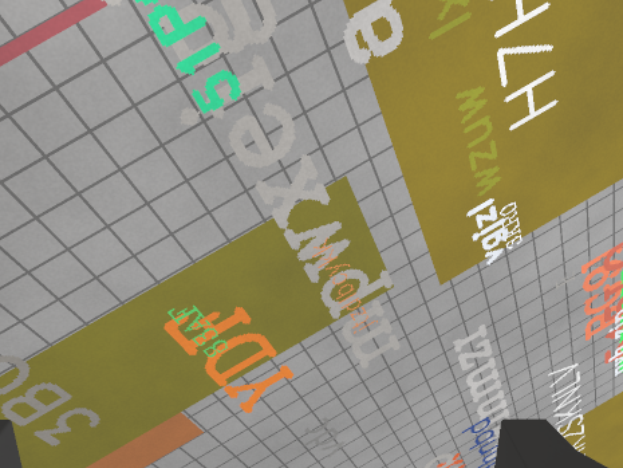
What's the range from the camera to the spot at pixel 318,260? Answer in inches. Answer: 6.3 inches.
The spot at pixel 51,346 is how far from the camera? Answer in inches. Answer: 5.6 inches.
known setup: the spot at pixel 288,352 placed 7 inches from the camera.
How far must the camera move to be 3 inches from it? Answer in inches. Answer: 4 inches.
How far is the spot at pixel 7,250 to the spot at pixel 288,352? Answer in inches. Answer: 3.7 inches.
